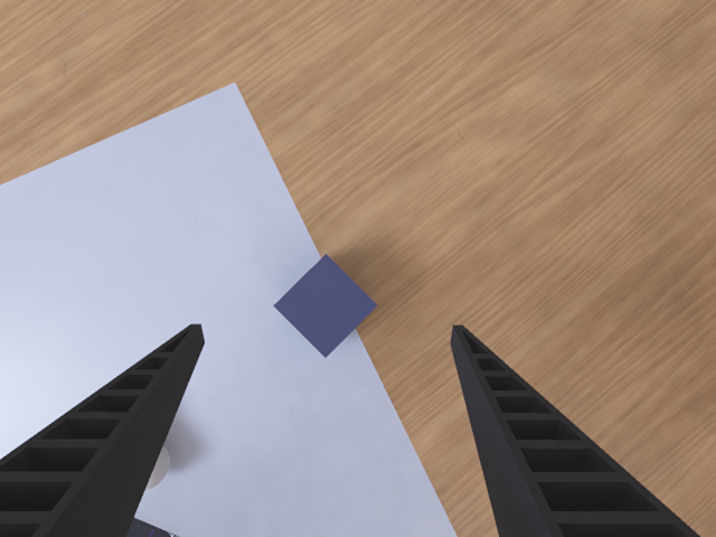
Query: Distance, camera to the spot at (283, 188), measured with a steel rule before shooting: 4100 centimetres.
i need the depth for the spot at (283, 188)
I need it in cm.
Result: It looks closer to 29.9 centimetres, so I'd double-check that 4100 centimetres.
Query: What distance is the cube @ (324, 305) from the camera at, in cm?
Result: 25.3 centimetres
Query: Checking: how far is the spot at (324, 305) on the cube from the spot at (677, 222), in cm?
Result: 28.4 centimetres
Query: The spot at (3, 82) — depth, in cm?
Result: 28.6 centimetres
